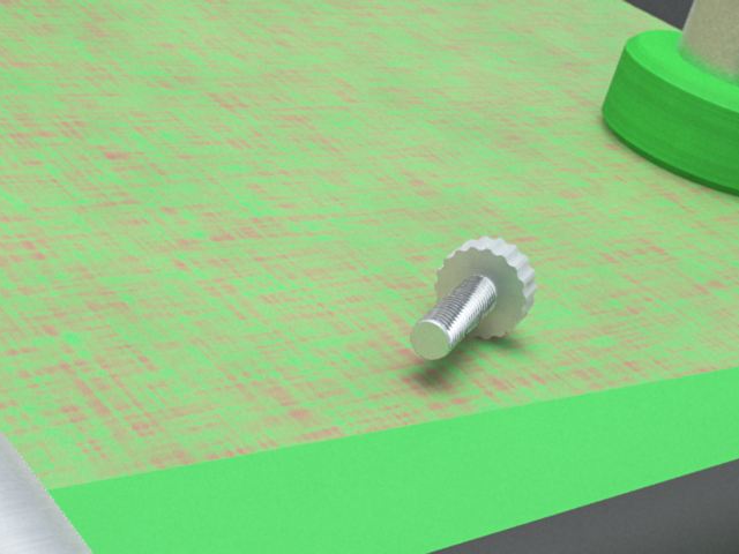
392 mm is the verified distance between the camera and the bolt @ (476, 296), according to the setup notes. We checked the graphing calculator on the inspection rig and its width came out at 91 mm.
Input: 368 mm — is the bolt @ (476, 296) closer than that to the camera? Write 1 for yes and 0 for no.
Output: 0
